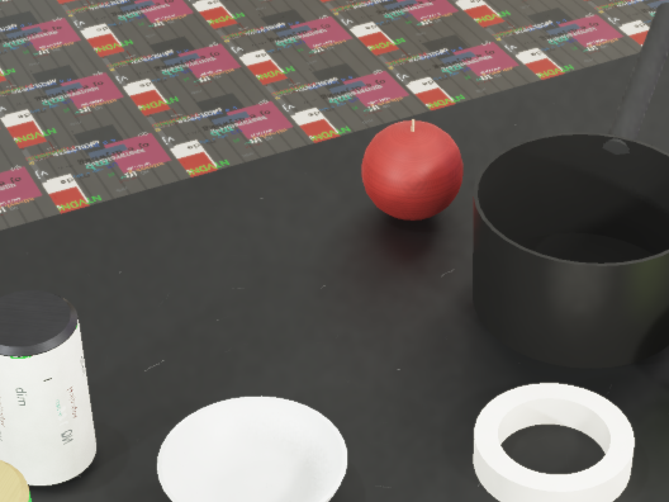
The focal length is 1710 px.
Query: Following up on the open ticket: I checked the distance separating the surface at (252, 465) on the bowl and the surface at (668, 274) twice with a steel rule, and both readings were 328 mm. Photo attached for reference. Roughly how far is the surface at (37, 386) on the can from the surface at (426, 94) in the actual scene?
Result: 2321 mm
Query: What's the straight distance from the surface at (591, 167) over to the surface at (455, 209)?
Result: 129 mm
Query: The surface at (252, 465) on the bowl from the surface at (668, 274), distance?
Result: 328 mm
